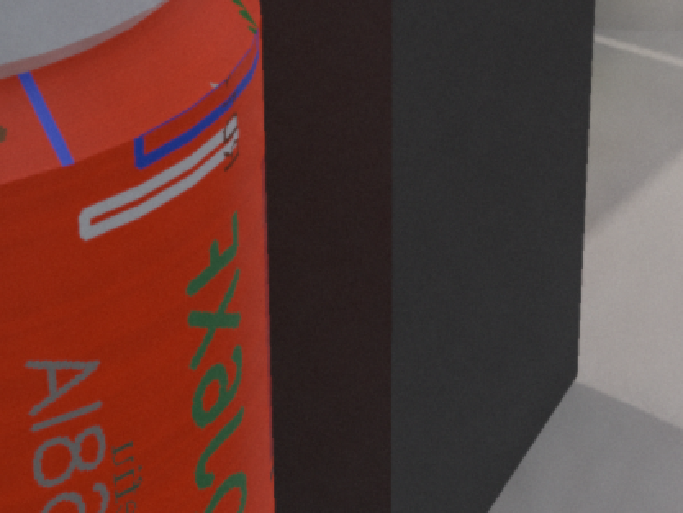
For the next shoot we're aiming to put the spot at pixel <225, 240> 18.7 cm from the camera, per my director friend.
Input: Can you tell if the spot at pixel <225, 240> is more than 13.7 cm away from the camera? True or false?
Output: true
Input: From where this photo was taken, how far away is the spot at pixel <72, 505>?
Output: 16.8 cm
